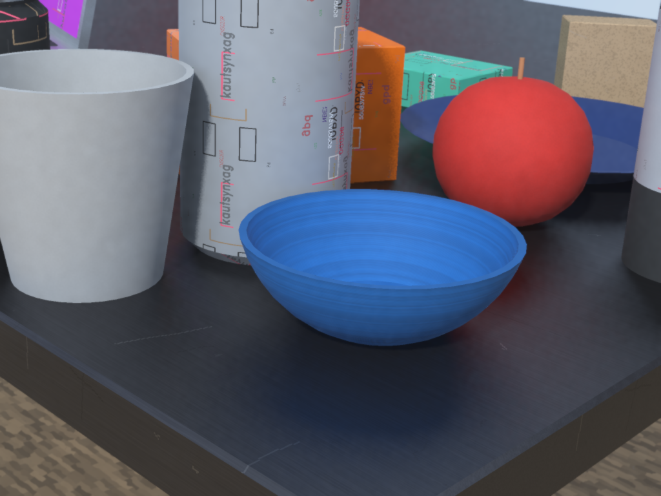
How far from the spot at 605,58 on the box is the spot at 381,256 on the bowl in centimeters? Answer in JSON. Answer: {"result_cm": 37.1}
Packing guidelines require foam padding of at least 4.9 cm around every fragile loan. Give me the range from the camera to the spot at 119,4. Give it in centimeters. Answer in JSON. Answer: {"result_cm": 118.7}
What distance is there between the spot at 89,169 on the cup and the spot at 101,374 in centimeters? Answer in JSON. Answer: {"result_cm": 7.8}
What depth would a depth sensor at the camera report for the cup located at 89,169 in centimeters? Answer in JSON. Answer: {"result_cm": 38.1}
